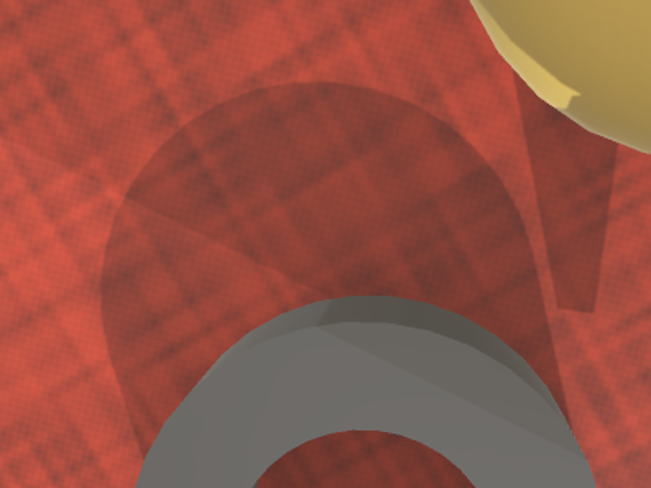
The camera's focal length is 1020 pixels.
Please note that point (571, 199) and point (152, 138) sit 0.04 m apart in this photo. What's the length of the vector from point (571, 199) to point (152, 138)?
0.04 m
